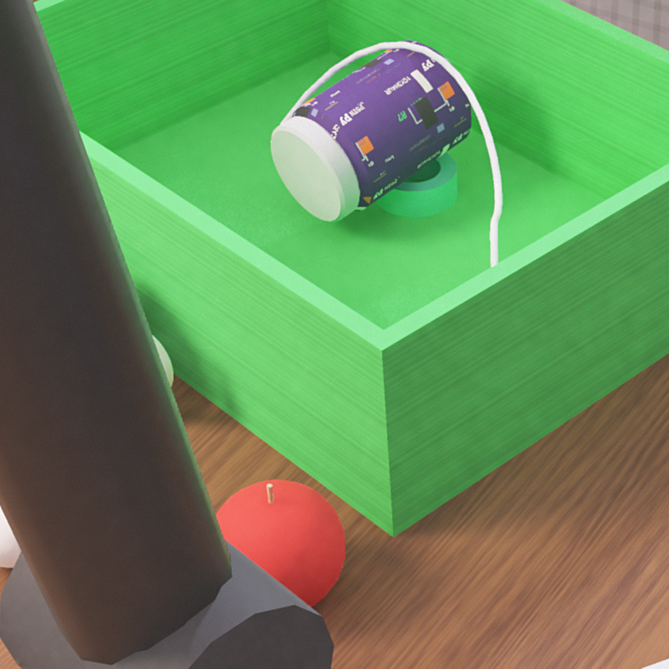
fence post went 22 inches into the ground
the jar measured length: 4.7 inches
